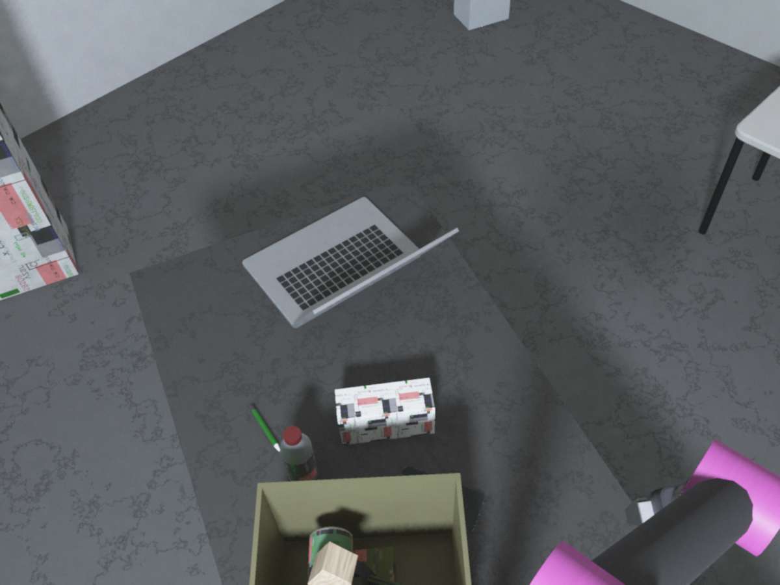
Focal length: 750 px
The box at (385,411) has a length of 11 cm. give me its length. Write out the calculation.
Actual size = 11.0 cm (your figure)
No estimate is needed, so the answer is 11.0 cm.
